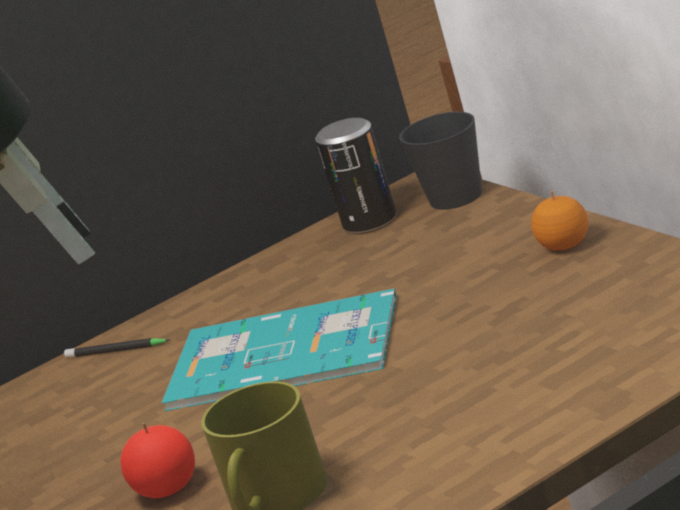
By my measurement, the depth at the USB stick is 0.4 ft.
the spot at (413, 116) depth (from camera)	15.9 ft
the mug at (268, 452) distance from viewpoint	5 ft
